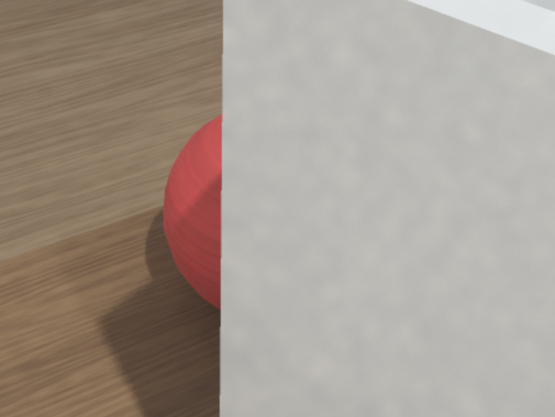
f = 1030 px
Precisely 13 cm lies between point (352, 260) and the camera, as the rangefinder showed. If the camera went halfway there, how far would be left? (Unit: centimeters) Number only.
6.5
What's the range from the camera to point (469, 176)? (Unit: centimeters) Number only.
11.1
